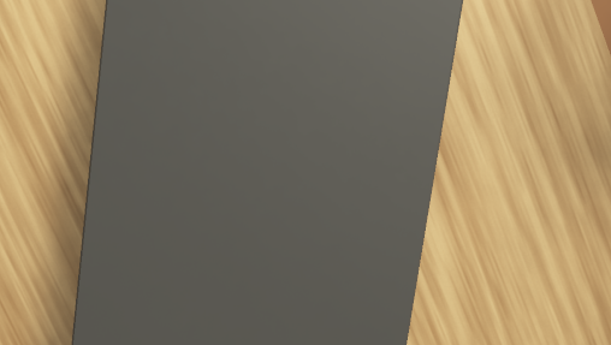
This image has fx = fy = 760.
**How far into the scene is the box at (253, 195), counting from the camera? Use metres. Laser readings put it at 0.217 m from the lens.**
0.217

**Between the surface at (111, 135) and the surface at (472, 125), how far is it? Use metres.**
0.11

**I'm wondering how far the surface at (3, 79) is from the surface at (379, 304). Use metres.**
0.133

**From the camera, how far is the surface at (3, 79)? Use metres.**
0.233

